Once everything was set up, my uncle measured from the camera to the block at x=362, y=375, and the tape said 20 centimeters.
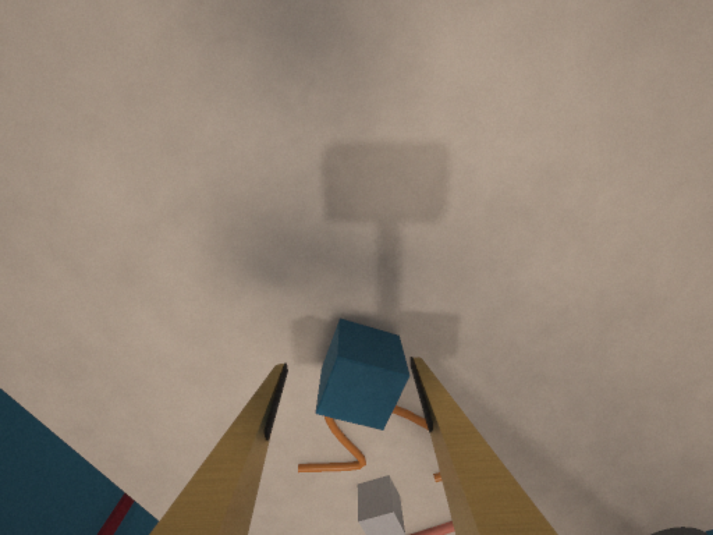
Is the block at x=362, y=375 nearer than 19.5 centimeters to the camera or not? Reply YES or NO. NO
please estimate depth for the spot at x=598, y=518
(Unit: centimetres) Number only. 33.2
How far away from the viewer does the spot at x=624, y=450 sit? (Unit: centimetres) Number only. 29.7
